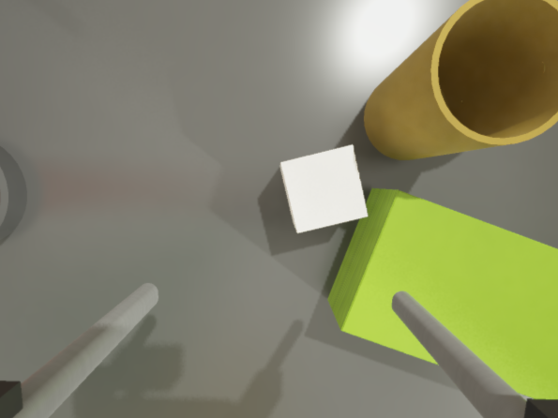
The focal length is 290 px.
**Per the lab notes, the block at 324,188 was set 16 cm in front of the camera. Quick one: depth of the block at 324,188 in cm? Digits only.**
16

